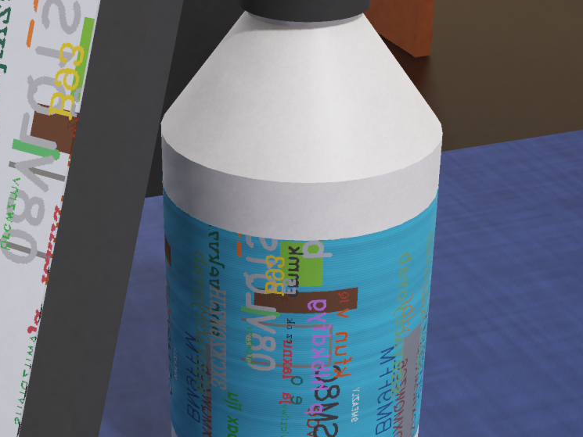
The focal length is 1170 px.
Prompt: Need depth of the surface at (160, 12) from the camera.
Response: 170 millimeters from the camera.

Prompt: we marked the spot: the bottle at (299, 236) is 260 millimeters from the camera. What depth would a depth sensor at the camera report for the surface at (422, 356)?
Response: Depth: 301 millimeters.

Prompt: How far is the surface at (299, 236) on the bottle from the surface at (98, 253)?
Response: I get 90 millimeters.

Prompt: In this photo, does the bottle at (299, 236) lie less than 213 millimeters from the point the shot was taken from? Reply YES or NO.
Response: NO.

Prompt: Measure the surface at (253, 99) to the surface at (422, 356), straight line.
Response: Straight line: 86 millimeters.

